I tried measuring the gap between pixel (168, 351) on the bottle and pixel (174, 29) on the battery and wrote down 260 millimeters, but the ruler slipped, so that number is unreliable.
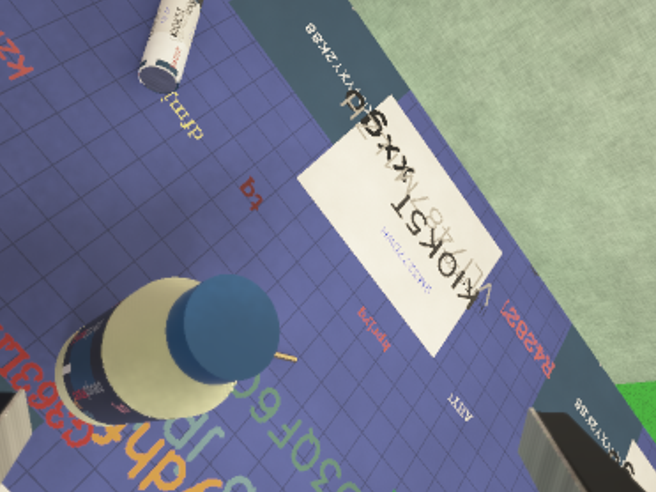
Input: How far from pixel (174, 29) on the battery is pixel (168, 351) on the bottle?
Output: about 197 millimeters
